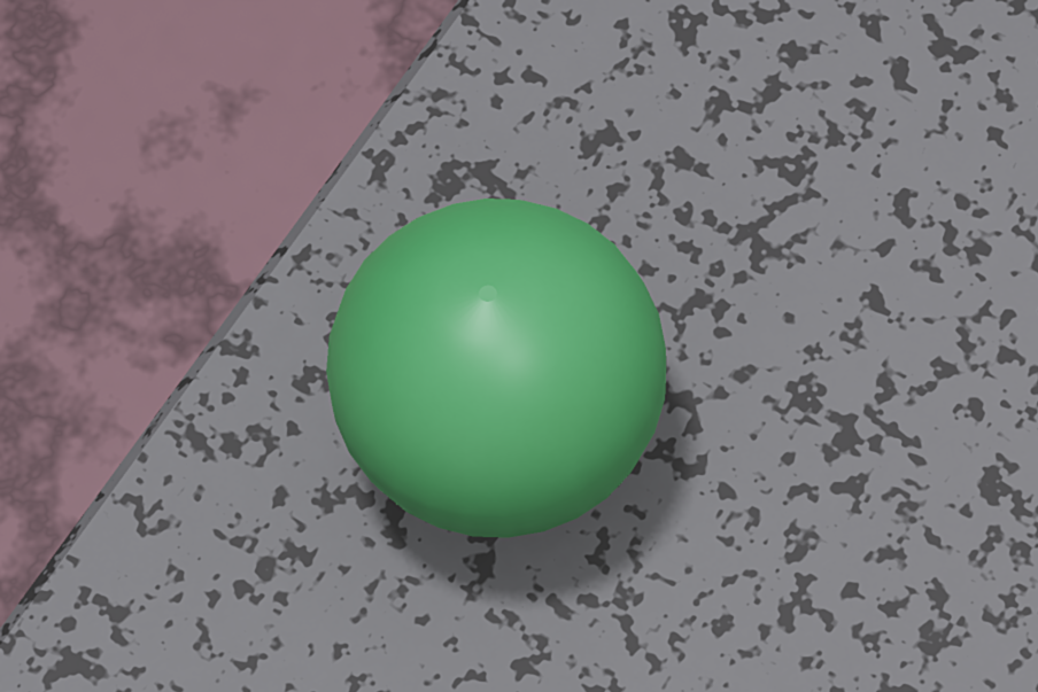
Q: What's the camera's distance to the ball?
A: The ball has a depth from the camera of 18.9 inches.
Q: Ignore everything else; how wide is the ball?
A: The ball has a width of 1.5 inches.
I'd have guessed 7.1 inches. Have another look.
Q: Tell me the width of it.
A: The width of the ball is 1.5 inches.
